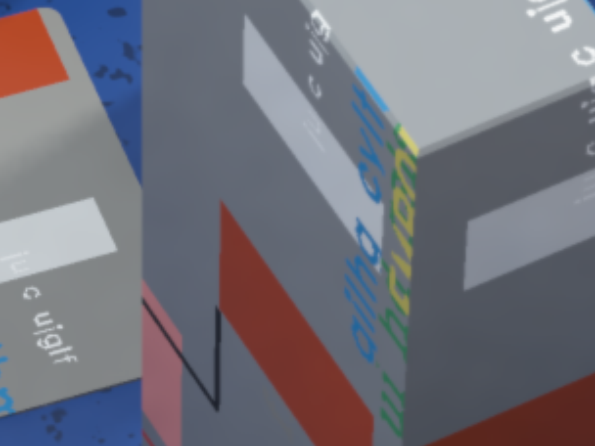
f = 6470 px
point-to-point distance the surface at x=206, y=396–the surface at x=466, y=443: 8 cm.
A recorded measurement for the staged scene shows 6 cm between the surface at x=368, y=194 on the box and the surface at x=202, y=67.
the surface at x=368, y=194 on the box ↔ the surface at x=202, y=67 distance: 6 cm.
